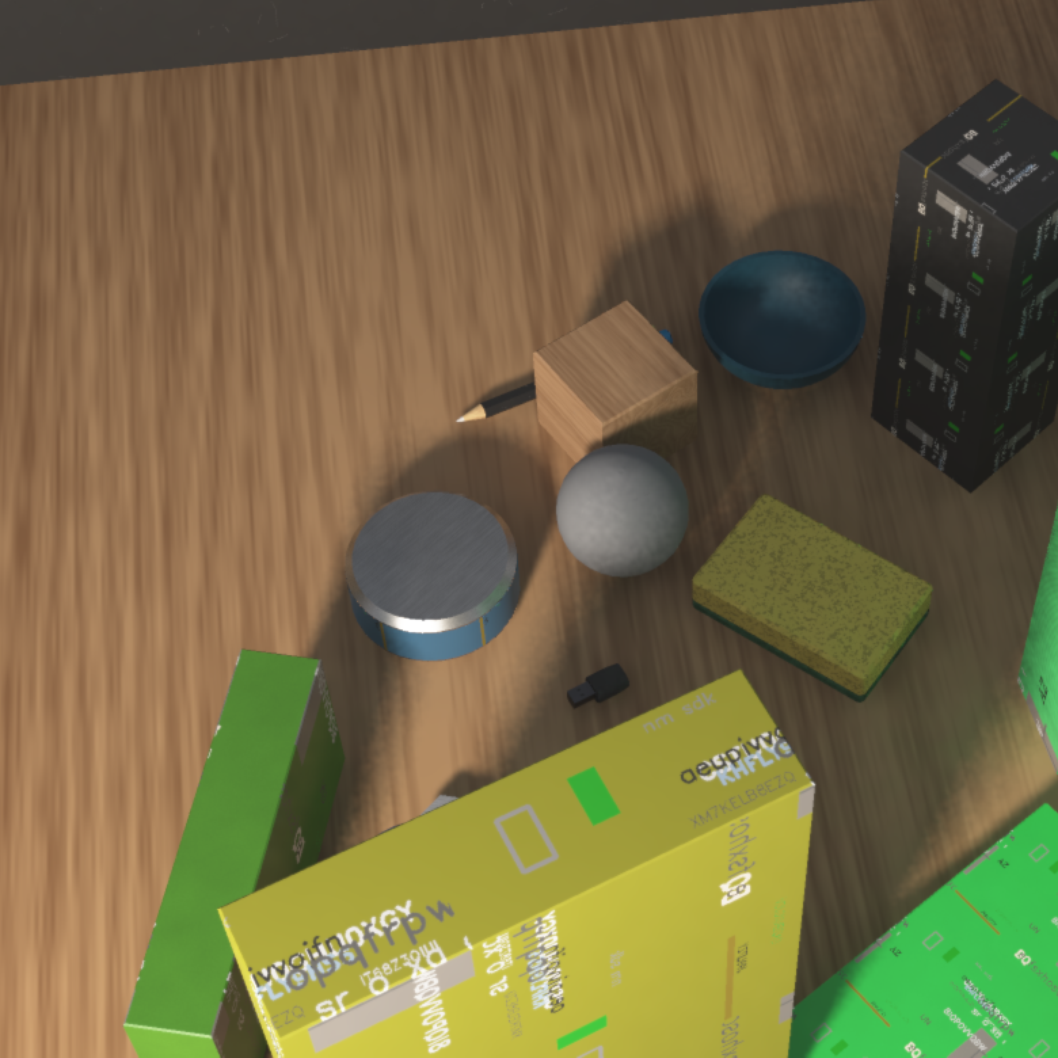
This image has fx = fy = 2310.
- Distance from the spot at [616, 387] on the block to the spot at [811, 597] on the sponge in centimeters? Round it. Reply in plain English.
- The segment joining the spot at [811, 597] on the sponge and the spot at [616, 387] on the block has a length of 15 cm.
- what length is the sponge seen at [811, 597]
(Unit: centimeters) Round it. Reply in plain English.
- The overall length of the sponge seen at [811, 597] works out to 11 cm.
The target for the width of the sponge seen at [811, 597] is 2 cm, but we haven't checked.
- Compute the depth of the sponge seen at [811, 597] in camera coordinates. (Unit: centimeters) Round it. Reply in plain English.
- Measured from the camera, the sponge seen at [811, 597] is 114 cm away.
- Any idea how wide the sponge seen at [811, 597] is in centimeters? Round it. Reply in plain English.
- For the sponge seen at [811, 597], the width is 7 cm.
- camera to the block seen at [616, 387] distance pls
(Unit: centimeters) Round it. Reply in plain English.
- The block seen at [616, 387] has a depth from the camera of 117 cm.
